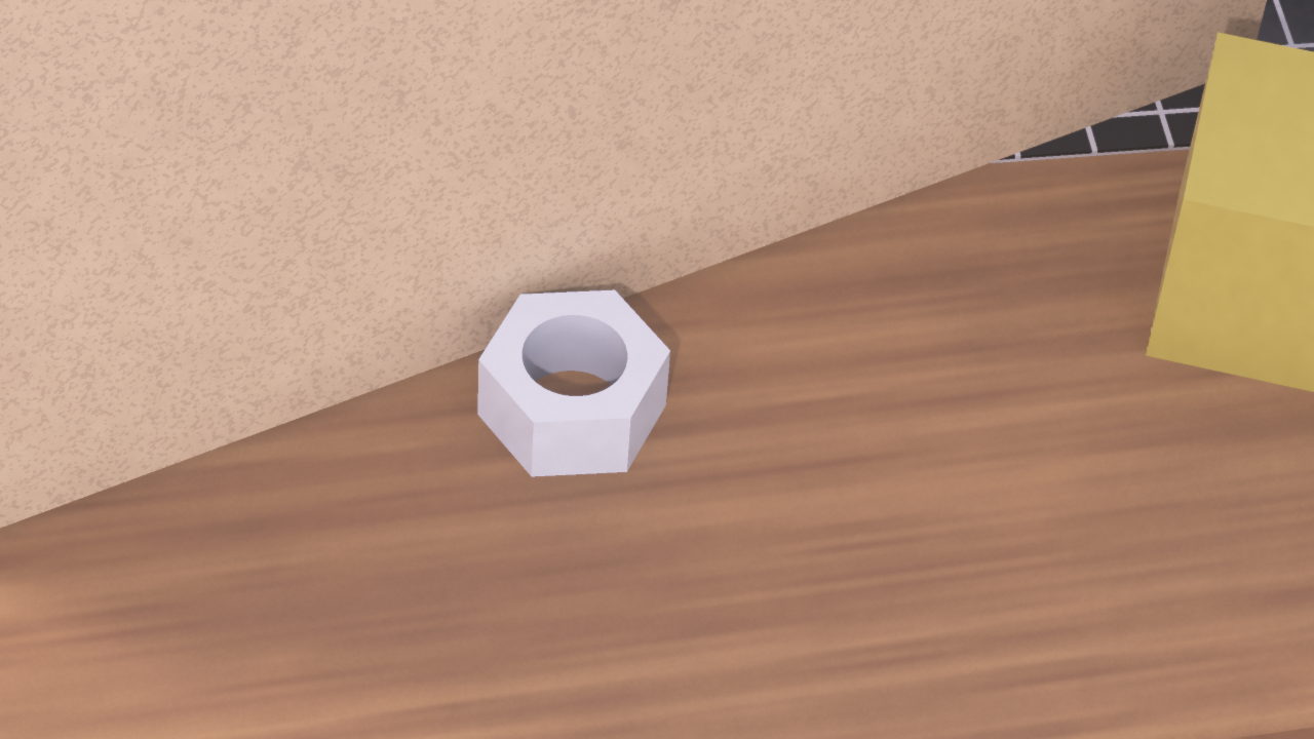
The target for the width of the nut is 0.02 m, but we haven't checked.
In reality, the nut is 0.036 m wide.
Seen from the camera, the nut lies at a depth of 0.704 m.
